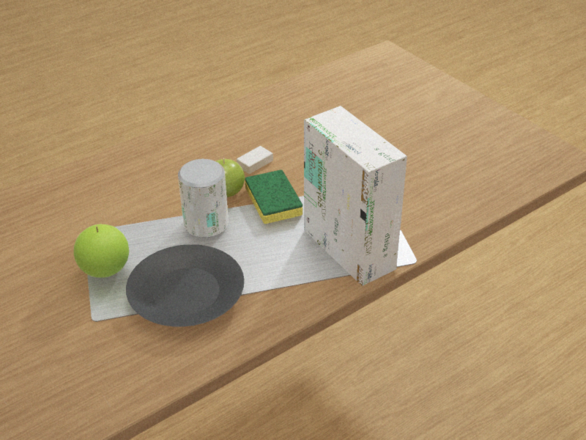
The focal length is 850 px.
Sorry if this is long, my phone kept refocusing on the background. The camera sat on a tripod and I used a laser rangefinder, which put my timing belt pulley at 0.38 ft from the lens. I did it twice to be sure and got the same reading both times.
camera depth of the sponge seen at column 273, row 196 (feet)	5
